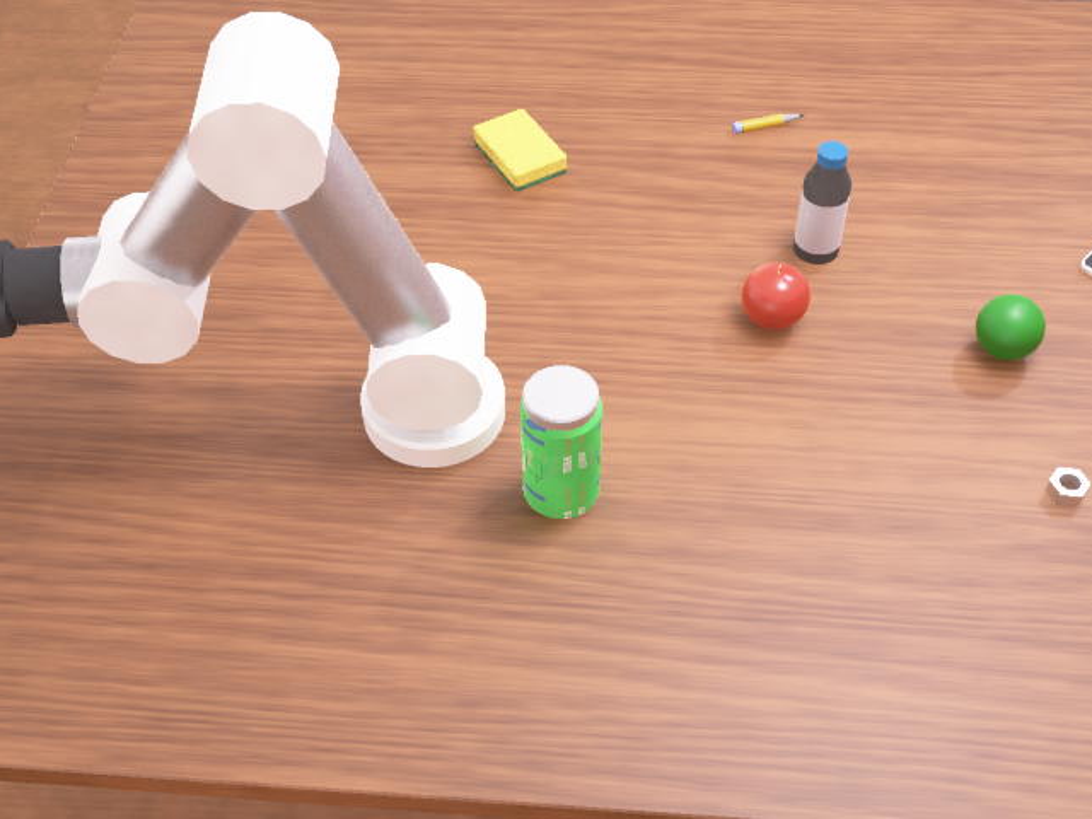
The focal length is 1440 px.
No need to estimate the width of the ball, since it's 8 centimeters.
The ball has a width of 8 centimeters.
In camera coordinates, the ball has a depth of 176 centimeters.
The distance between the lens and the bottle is 186 centimeters.
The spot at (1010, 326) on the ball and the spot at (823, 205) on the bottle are 28 centimeters apart.
